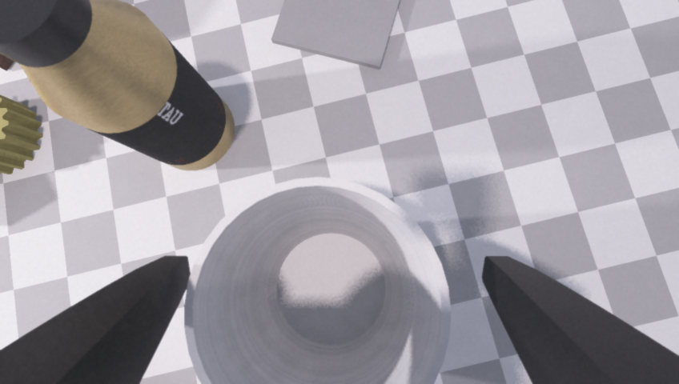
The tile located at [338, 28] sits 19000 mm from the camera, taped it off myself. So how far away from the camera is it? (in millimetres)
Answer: That 19000 mm doesn't fit this picture. I'd estimate 221 mm.
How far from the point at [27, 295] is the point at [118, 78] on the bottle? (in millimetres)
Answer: 161 mm
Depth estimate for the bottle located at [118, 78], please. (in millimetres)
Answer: 127 mm
